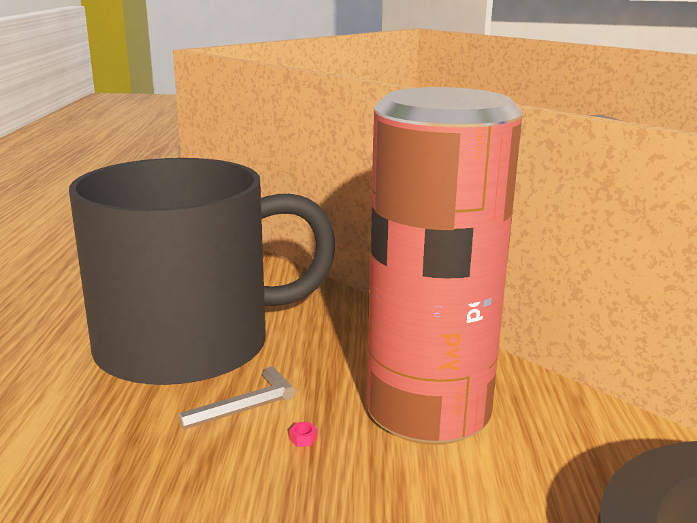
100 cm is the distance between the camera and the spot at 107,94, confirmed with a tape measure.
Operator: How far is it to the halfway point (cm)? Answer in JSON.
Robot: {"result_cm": 50}
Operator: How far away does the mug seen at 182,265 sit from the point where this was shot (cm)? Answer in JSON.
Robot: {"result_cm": 31.1}
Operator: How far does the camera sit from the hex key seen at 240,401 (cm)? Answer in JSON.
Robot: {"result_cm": 30.9}
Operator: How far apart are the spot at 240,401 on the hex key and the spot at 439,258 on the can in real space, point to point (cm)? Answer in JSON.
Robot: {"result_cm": 11}
